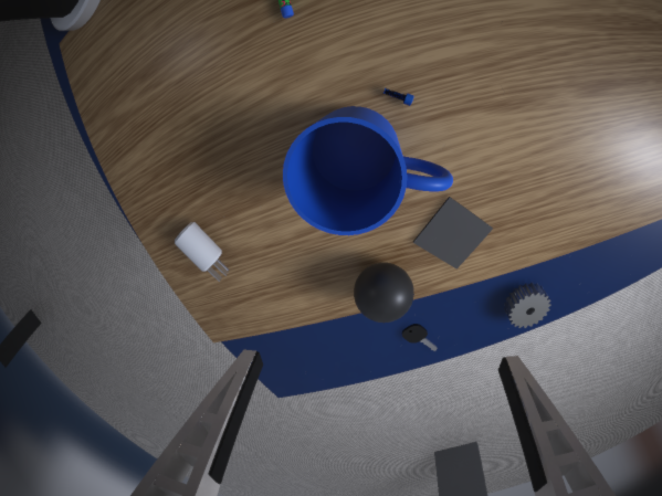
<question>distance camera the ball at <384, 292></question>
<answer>25.8cm</answer>
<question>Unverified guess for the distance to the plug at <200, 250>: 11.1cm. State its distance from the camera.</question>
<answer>29.3cm</answer>
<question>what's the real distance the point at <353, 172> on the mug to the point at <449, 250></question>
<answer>11.8cm</answer>
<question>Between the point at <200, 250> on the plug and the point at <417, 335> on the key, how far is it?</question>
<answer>25.6cm</answer>
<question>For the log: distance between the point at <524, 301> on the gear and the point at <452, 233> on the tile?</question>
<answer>11.7cm</answer>
